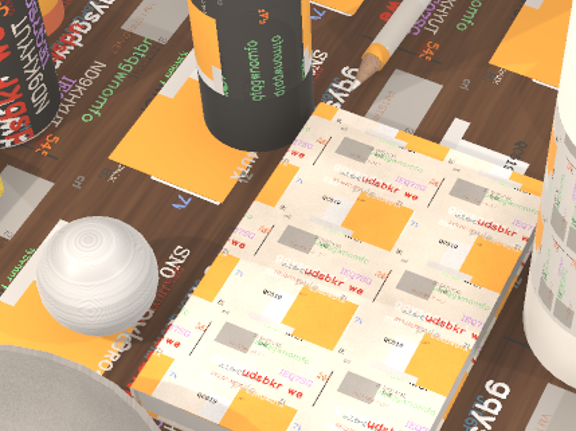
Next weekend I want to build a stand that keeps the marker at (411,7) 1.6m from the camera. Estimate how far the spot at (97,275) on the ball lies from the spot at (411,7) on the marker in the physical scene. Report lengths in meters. 0.263
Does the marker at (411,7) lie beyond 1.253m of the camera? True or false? false
